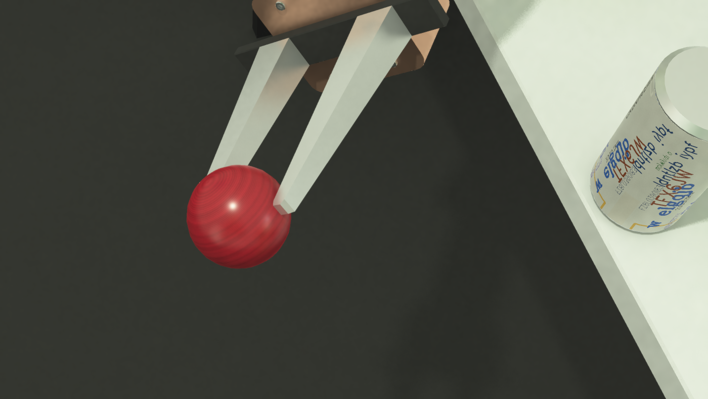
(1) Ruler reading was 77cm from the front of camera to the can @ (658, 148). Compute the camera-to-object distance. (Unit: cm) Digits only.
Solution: 77
